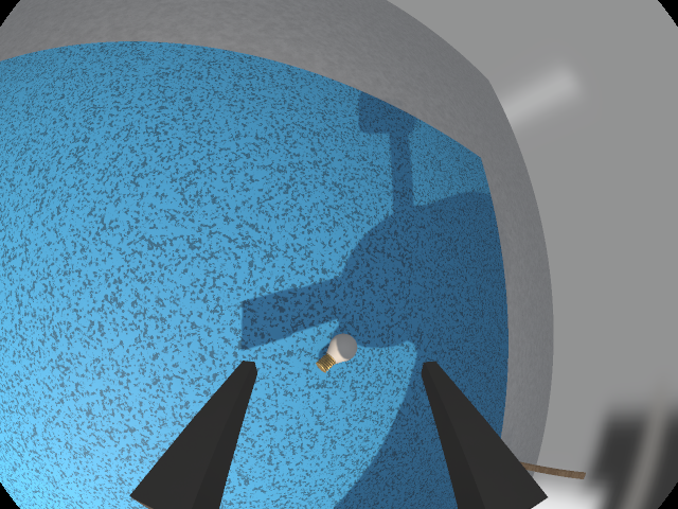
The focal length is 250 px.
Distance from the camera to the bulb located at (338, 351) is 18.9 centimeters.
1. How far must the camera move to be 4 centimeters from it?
14.9 centimeters
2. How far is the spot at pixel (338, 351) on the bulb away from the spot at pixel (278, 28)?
About 208.9 centimeters
